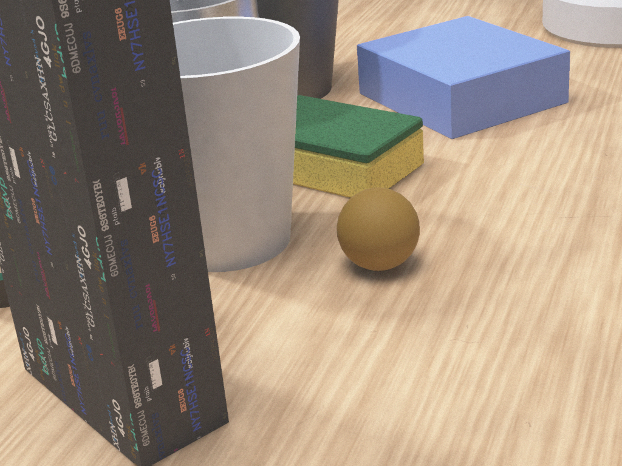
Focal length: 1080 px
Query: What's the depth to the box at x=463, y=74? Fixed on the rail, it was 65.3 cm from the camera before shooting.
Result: 65.3 cm.
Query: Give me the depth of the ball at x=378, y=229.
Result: Around 49.8 cm.
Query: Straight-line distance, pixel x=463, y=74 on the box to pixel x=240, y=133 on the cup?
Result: Around 20.9 cm.
